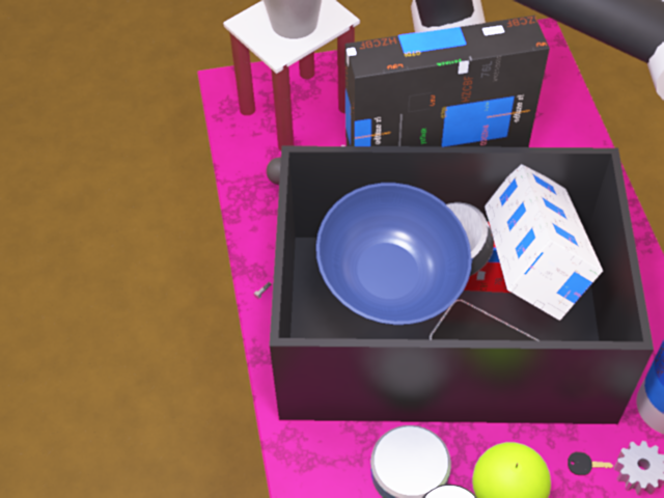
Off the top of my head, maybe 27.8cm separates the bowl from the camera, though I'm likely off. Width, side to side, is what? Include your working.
Distance ≈ 111.0 cm
Endpoints: (316, 254), (470, 254)
Size in the image = 470 - 316 = 154 px
Focal length ≈ 1050 px
Actual size = distance × size in the image / focal length = 111.0 × 154 / 1050 = 16.3 cm
